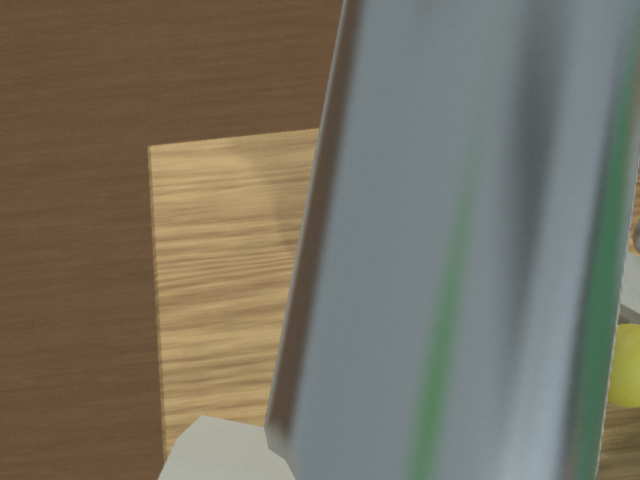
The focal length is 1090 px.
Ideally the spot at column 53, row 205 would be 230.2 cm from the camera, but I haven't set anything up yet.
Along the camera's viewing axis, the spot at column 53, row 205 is 180.8 cm out.
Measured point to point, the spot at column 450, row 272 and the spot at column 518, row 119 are 2.7 cm apart.
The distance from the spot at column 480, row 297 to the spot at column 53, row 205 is 170.2 cm.
